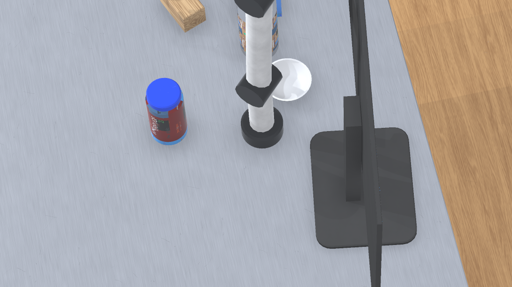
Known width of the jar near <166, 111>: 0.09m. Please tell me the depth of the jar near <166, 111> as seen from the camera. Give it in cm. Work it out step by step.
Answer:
Actual size = 9.0 cm (your figure)
Edges: (147, 114), (184, 108)
Size in the image = √((184 - 147)² + (114 - 108)²) = 37 px
Focal length ≈ 2160 px
Distance = focal length × actual size / size in the image = 2160 × 9.0 / 37 = 525.4 cm
